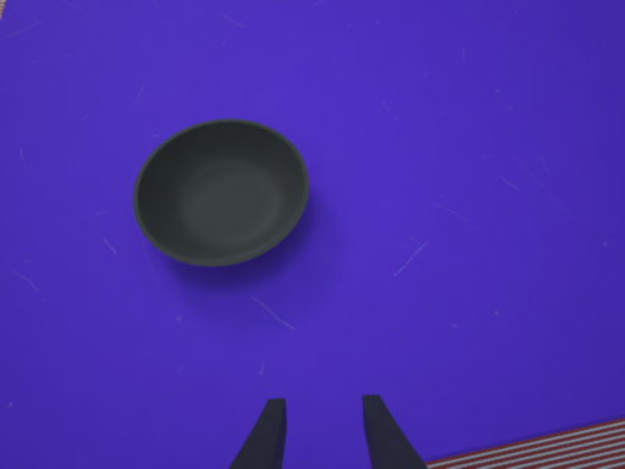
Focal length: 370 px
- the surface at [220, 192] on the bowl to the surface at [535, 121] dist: 9.5 in.
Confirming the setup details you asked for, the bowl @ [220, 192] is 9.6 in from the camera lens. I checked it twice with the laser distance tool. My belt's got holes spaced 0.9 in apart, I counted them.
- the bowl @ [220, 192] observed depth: 9.6 in.
